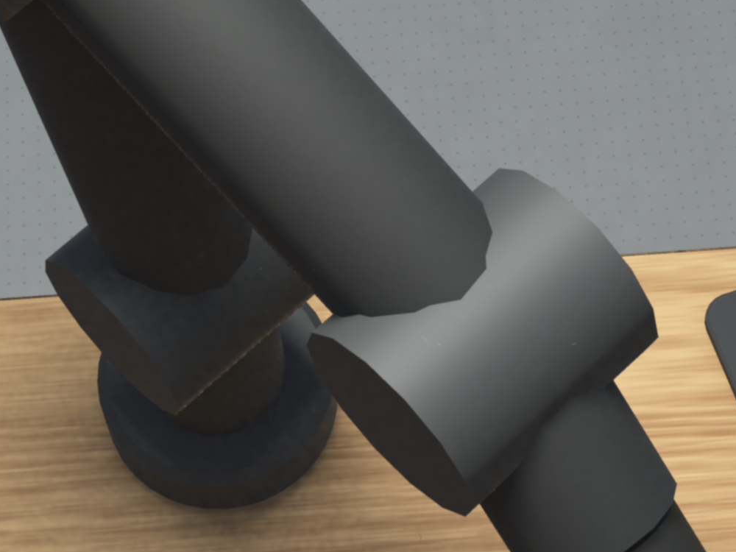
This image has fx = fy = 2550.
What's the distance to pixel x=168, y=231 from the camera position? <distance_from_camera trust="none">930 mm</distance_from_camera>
839 mm
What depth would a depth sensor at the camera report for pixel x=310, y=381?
997 mm
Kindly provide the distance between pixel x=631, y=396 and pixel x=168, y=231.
263 mm
